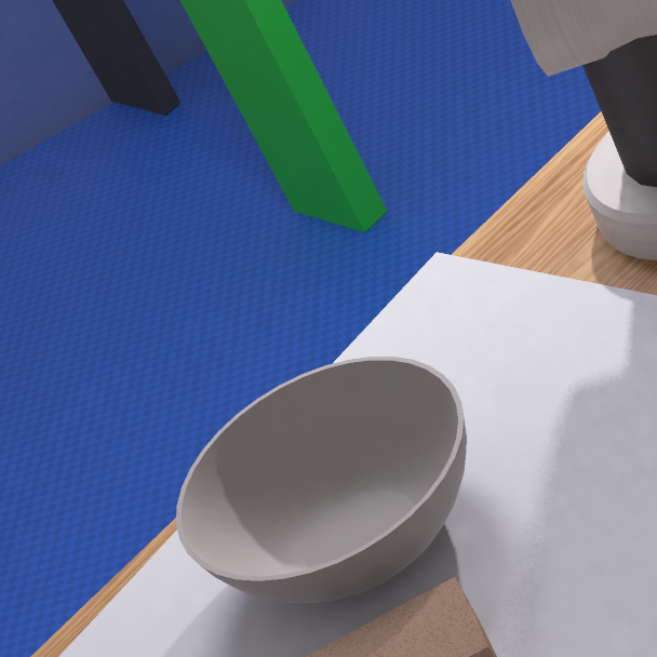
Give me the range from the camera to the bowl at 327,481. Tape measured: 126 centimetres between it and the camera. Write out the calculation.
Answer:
Depth = 126.0 cm (your figure)
Answer: 126.0 cm
